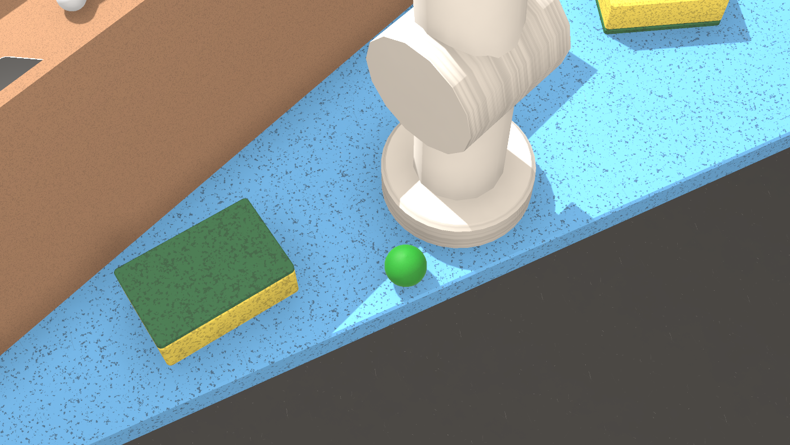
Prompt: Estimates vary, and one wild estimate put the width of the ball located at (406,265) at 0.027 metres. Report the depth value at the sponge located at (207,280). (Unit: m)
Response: about 0.732 metres

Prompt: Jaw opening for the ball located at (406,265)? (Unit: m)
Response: about 0.032 metres

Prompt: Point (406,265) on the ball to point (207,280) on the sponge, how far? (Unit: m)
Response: about 0.148 metres

